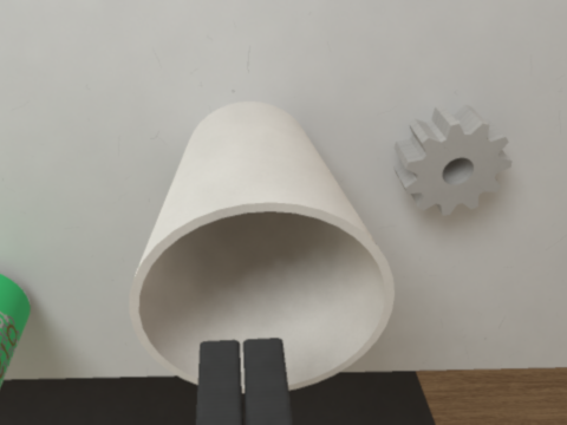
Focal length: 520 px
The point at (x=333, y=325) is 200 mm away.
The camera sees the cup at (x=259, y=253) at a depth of 243 mm.
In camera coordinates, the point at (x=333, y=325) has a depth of 200 mm.
